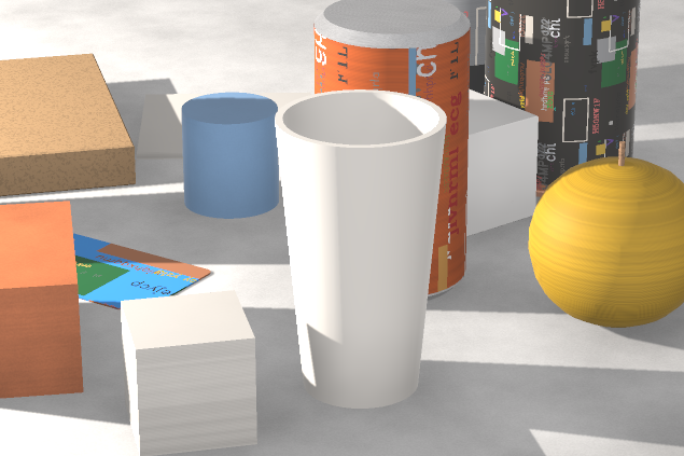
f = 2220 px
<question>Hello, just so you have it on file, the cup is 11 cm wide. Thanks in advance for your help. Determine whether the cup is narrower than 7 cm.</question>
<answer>No.</answer>
